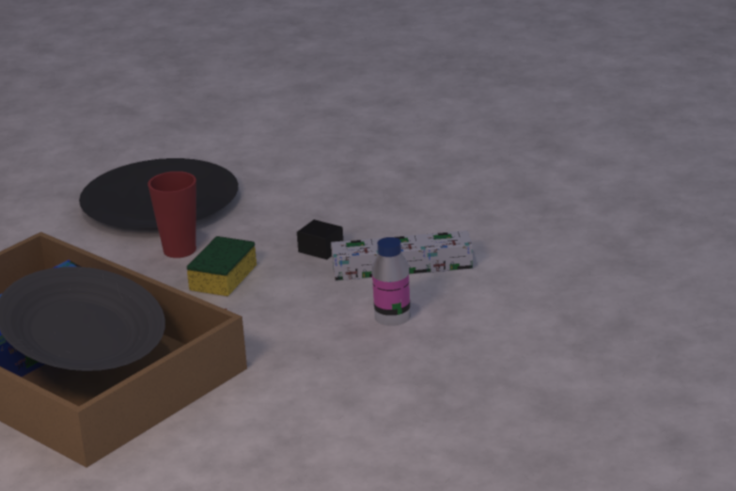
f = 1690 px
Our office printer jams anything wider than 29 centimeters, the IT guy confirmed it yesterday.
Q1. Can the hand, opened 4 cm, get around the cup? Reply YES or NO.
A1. NO

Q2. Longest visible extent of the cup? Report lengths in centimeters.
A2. 12 cm

